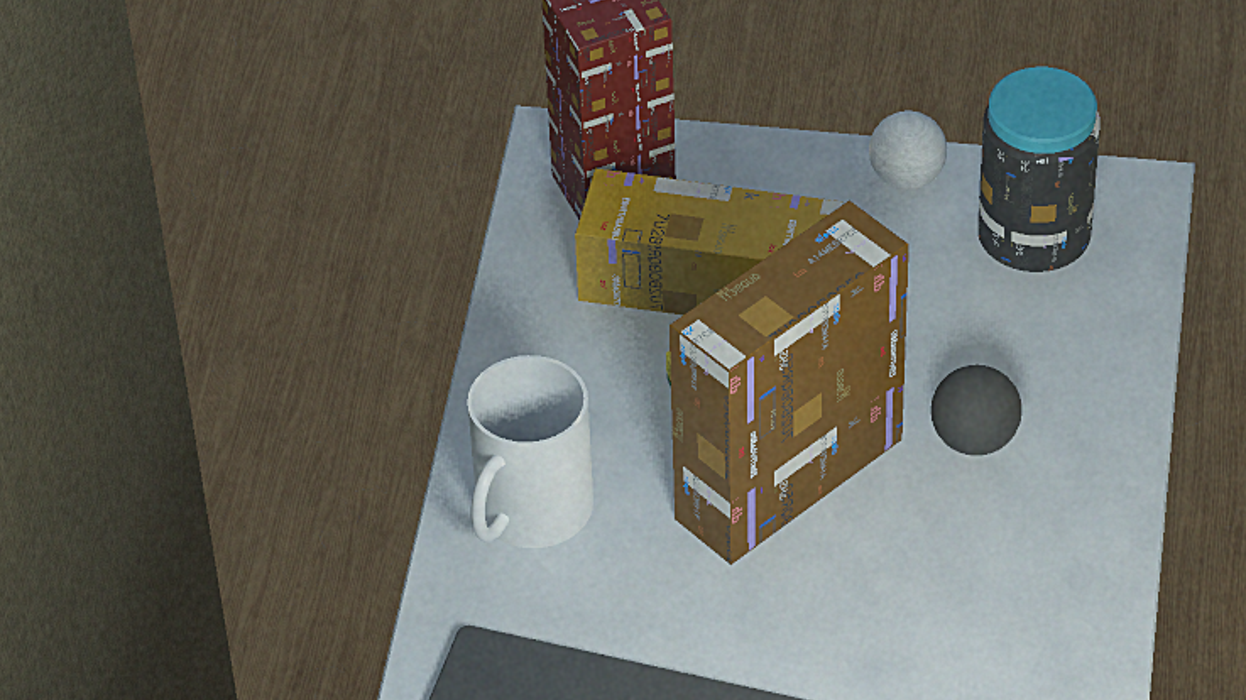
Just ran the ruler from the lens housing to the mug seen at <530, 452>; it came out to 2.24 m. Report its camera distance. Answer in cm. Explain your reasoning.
Distance = 224.0 cm (your figure)
There's nothing to calculate: the depth is 224.0 cm.
